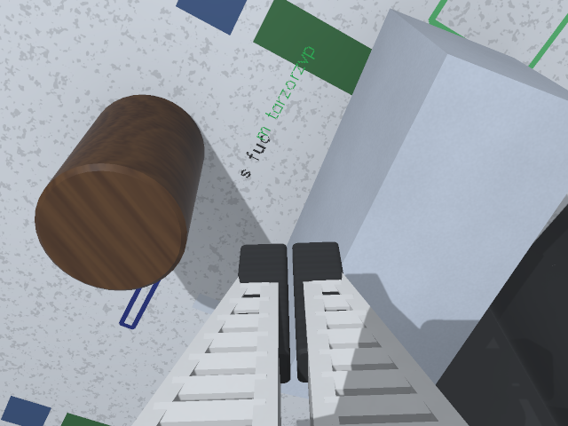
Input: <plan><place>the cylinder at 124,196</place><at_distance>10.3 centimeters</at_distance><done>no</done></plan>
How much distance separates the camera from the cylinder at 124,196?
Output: 13.6 centimeters
